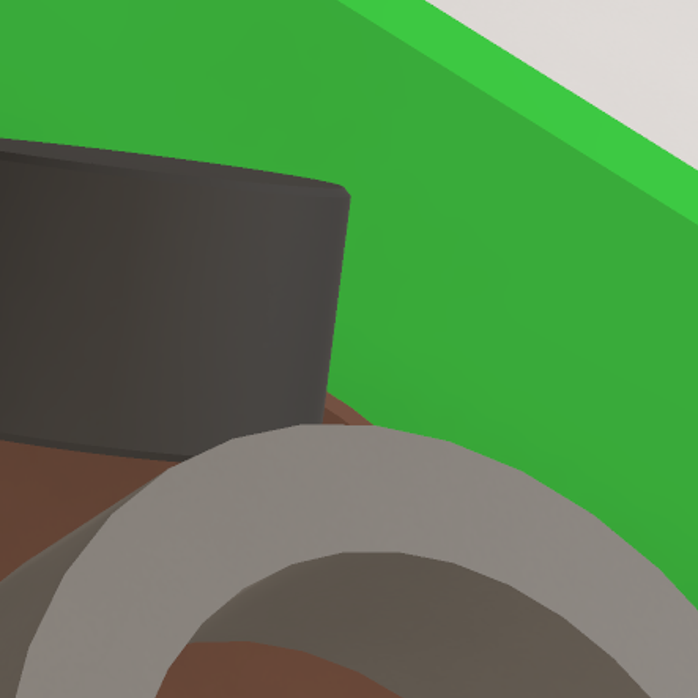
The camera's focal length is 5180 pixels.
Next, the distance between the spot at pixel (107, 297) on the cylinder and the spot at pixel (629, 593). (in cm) 7.2cm
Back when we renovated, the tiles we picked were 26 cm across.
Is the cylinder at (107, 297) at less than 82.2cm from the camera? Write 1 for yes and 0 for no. 1
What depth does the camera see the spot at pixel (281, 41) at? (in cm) 61.8cm
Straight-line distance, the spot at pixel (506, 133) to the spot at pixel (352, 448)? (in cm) 13.5cm
